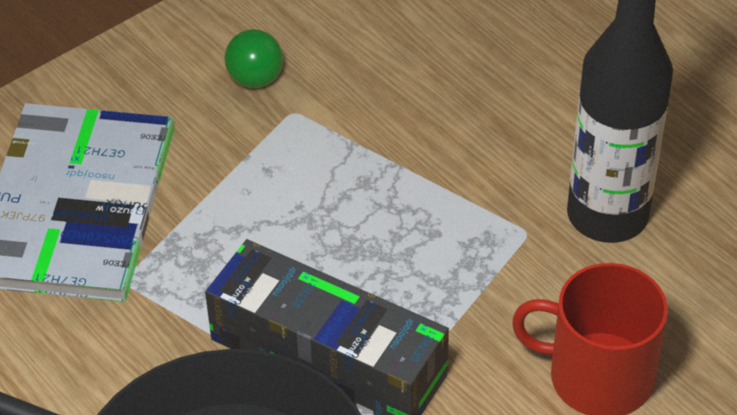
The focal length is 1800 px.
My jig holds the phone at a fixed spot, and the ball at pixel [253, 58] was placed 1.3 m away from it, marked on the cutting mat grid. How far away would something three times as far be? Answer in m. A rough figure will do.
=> 3.9 m
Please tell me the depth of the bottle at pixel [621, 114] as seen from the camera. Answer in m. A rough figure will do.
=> ~1.1 m
